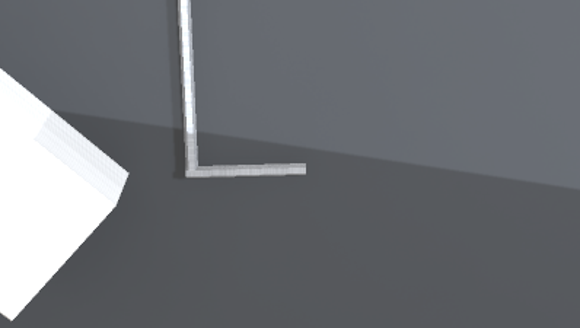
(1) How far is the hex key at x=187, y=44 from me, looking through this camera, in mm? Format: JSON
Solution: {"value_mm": 217}
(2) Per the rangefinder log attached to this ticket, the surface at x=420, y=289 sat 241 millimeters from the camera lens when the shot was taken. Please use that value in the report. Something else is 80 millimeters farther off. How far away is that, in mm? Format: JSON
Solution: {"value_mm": 321}
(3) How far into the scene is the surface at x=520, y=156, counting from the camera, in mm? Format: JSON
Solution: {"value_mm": 233}
